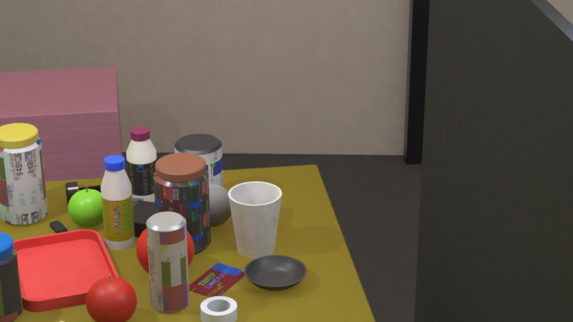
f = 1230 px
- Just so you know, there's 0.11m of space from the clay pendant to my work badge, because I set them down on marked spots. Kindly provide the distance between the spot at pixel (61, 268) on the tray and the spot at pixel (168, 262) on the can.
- 0.22m
